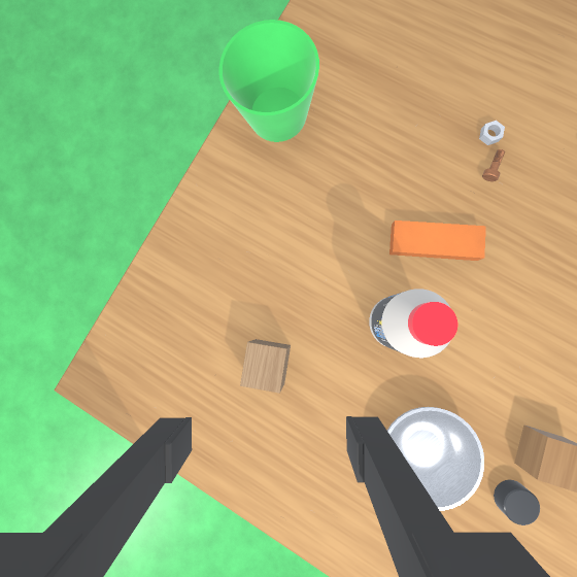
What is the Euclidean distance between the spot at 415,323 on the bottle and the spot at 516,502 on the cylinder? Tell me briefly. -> Looks like 0.224 m.
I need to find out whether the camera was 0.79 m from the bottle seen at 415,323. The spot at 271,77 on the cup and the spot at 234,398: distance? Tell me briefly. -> 0.34 m or so.
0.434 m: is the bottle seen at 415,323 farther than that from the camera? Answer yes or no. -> No
